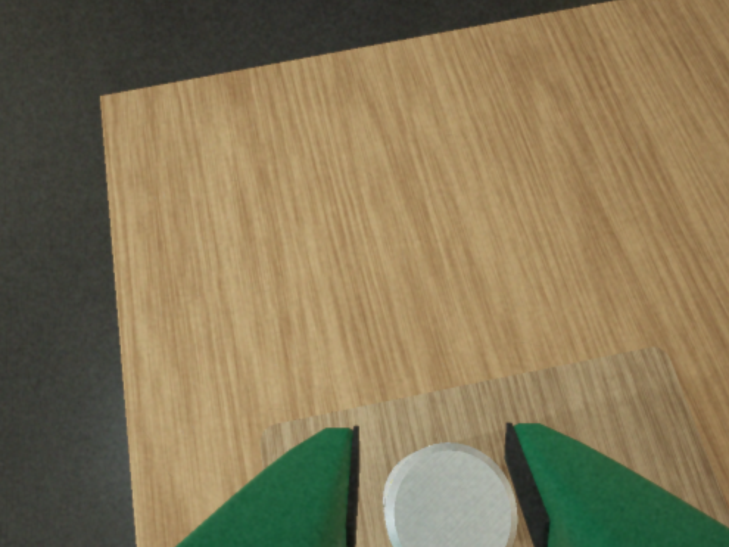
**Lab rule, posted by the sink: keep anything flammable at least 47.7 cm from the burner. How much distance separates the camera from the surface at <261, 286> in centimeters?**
43.9

